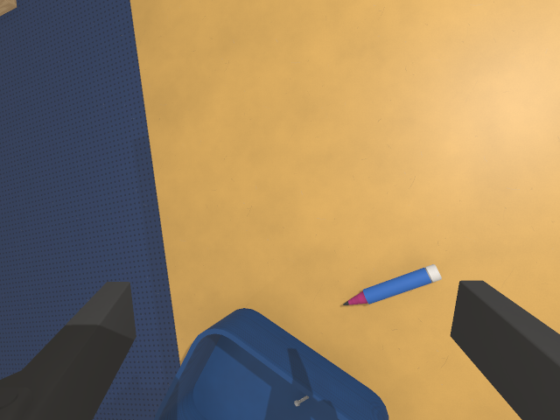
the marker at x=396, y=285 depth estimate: 0.32 meters
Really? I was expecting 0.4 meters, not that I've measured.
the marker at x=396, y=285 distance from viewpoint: 0.32 meters
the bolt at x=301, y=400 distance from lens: 0.35 meters
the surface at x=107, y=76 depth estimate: 1.52 meters
